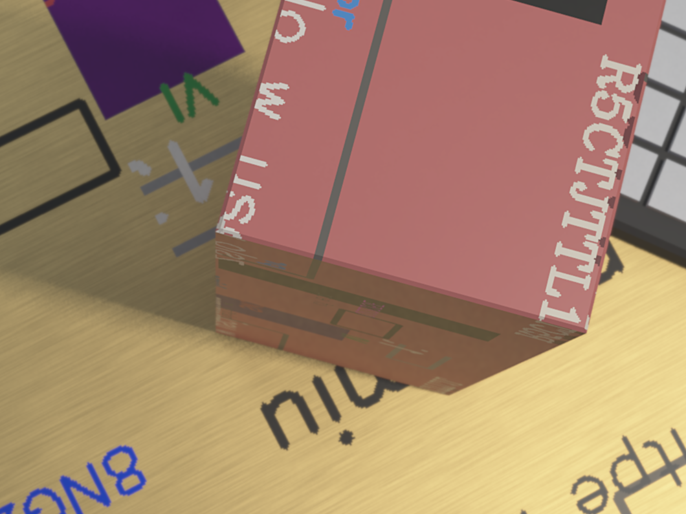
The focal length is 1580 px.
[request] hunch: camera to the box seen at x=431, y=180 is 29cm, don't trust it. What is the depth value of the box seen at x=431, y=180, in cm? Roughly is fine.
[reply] Roughly 31cm.
